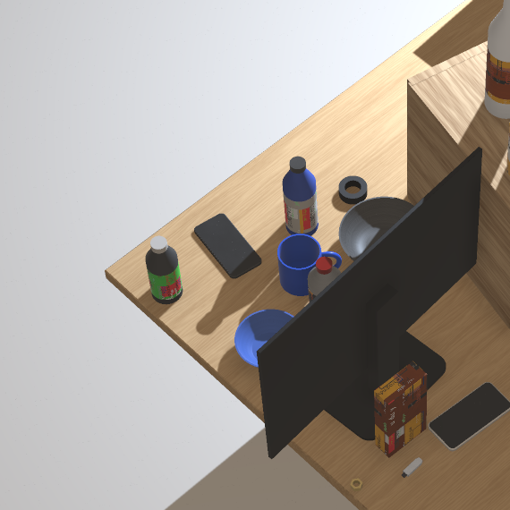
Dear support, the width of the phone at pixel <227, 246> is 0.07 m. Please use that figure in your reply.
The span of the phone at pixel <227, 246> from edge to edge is 0.07 m.
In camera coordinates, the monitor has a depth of 3.41 m.
